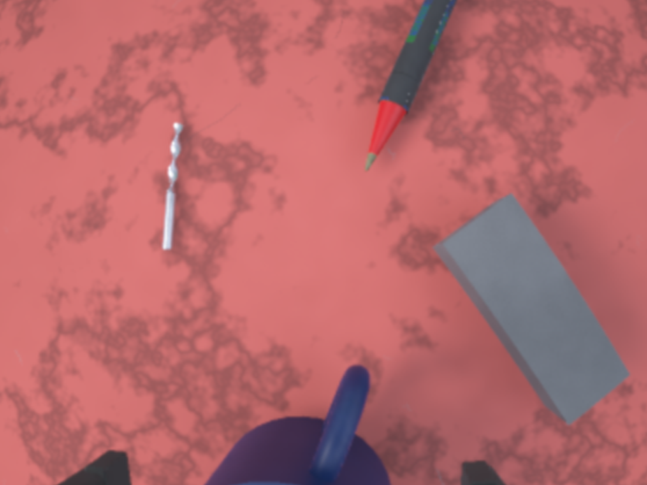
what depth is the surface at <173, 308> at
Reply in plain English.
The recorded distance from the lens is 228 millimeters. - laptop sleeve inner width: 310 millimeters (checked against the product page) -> It's 228 millimeters, as stated.
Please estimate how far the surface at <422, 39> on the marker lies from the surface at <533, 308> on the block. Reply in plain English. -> I get 123 millimeters.
